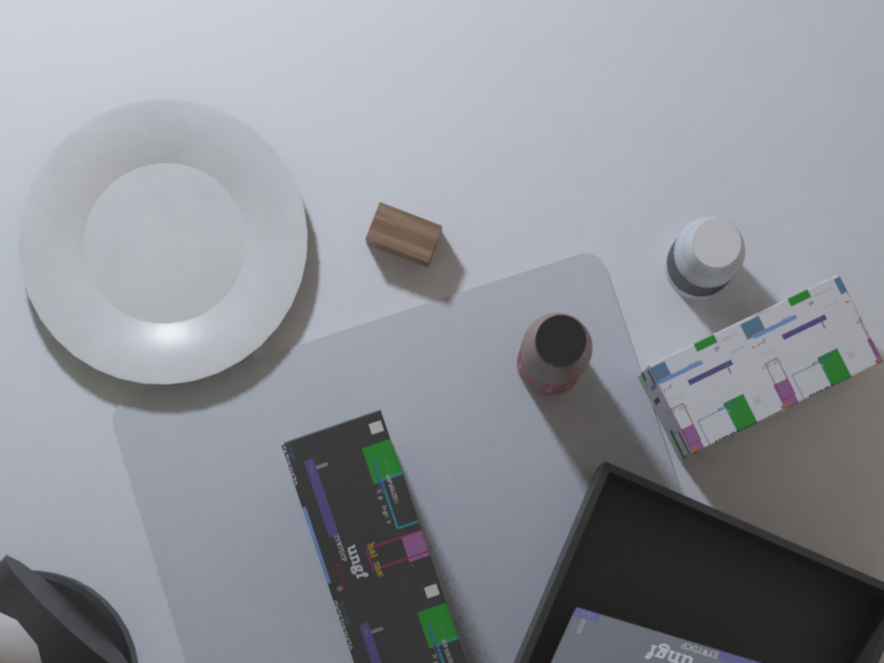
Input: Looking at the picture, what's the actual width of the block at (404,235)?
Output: 3 centimeters
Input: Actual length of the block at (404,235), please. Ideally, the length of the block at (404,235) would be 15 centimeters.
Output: Probably 5 centimeters.
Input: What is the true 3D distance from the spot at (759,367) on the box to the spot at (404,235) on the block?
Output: 24 centimeters or so.
